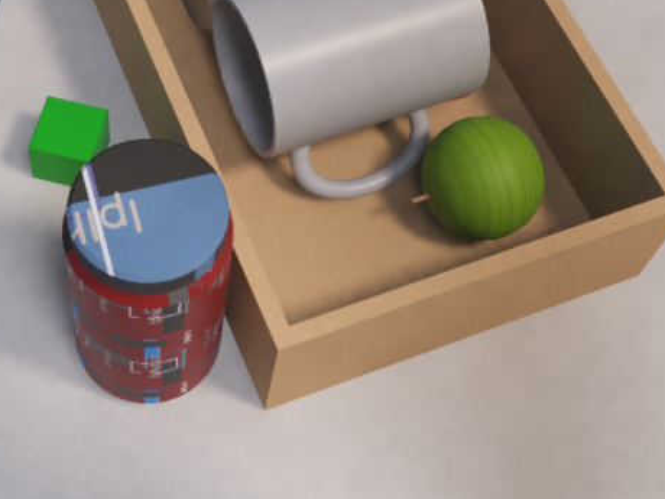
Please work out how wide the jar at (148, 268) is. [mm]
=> About 63 mm.
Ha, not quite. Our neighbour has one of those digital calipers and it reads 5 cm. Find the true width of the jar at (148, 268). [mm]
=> 50 mm.
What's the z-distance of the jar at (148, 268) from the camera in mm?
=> About 391 mm.
